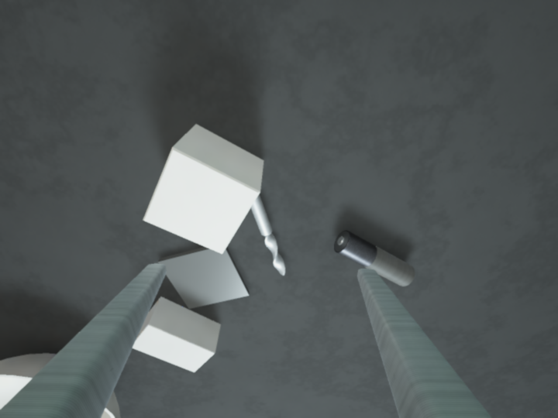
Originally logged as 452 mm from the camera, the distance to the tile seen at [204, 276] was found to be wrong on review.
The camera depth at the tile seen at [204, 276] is 232 mm.
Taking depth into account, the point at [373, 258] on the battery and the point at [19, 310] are 313 mm apart.
